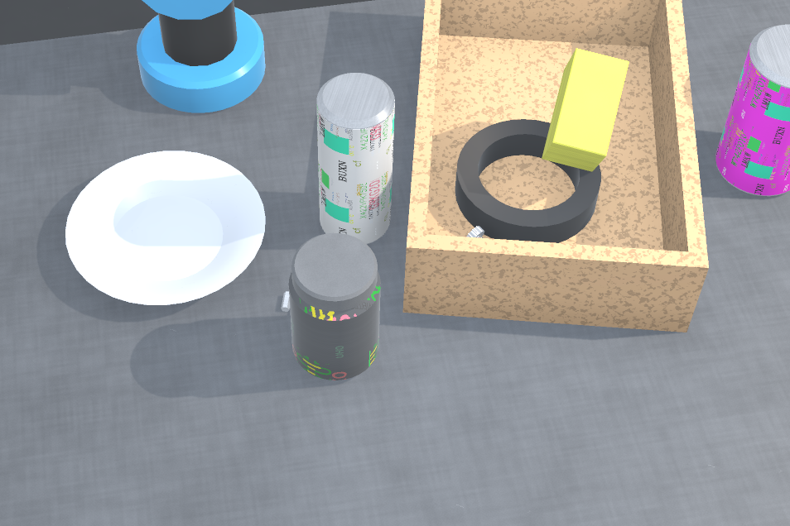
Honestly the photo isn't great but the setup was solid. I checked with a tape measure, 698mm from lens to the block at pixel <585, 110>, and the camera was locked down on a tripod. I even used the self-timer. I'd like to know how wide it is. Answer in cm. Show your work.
Distance from the camera = 69.8 cm (from the question)
Opposite edges: (555, 102), (614, 117)
Size in the image = √((614 - 555)² + (117 - 102)²) = 61 px
Focal length ≈ 1350 px
True size = distance from the camera × size in the image / focal length = 69.8 × 61 / 1350 = 3.2 cm
